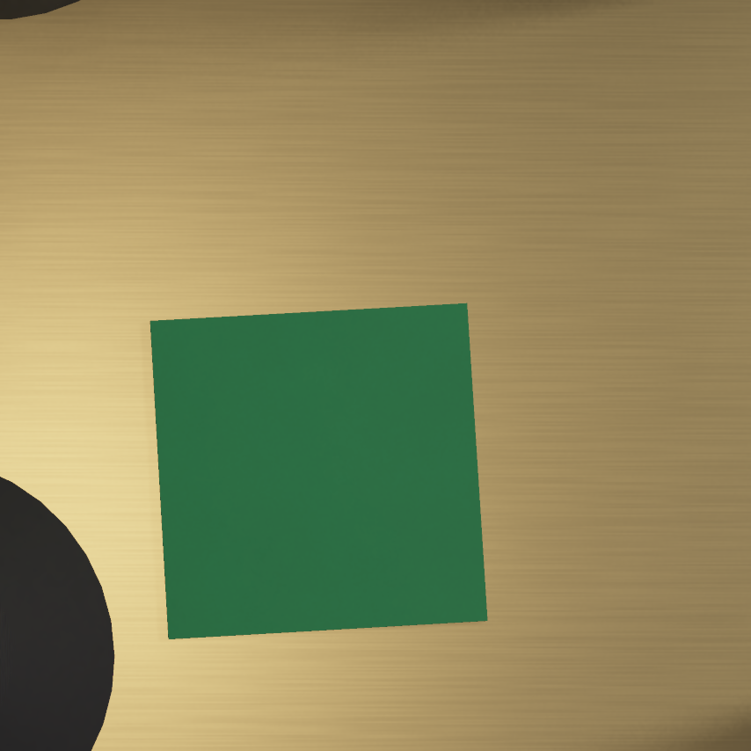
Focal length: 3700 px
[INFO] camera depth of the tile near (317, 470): 0.69 m.
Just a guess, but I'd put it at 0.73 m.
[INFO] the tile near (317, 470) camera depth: 0.69 m.
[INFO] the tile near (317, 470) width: 0.06 m.
